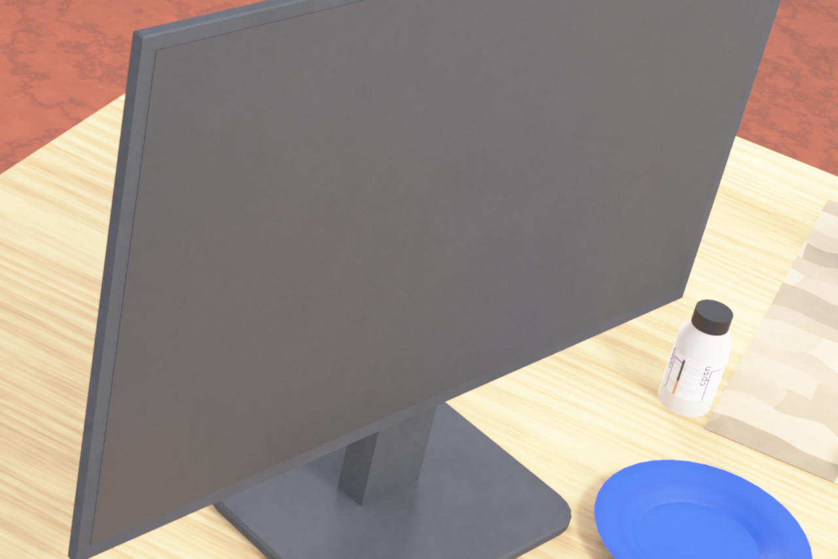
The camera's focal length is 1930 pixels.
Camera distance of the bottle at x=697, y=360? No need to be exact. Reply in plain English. The camera is 1.48 meters from the bottle at x=697, y=360.
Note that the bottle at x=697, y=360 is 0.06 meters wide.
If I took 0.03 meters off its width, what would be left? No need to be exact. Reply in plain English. Going by the figure you gave, it's 0.03 meters.
